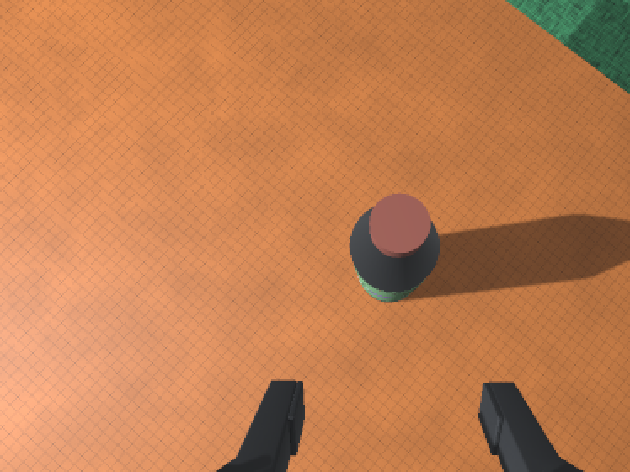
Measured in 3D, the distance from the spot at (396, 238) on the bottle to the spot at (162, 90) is 34cm.
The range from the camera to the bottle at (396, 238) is 19cm.
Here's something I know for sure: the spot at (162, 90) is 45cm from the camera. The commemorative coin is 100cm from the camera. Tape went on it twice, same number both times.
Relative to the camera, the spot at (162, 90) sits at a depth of 45cm.
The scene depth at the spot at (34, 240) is 43cm.
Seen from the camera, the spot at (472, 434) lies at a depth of 33cm.
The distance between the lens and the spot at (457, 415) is 33cm.
